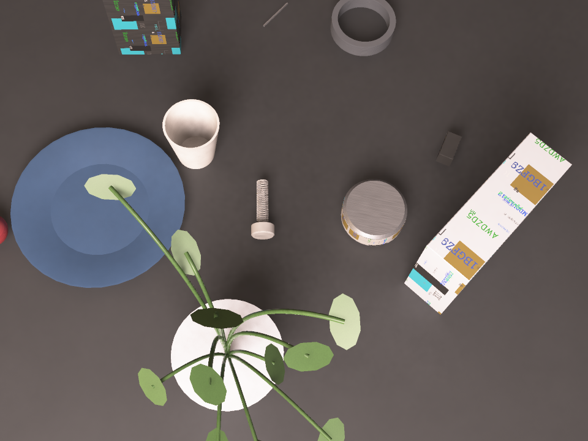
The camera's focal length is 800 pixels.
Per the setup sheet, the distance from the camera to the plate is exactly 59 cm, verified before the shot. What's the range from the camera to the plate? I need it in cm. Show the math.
Depth ≈ 59.0 cm (as stated)
So the depth is 59.0 cm.
